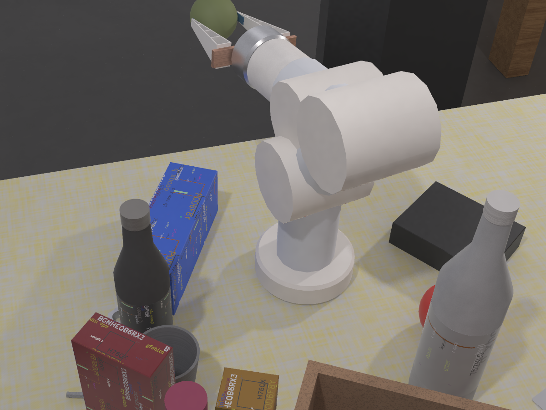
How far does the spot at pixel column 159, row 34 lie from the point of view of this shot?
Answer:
Roughly 2.852 m.
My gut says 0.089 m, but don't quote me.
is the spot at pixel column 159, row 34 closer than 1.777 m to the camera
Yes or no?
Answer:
No.
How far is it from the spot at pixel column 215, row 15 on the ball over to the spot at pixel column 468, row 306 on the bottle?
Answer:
Roughly 0.532 m.
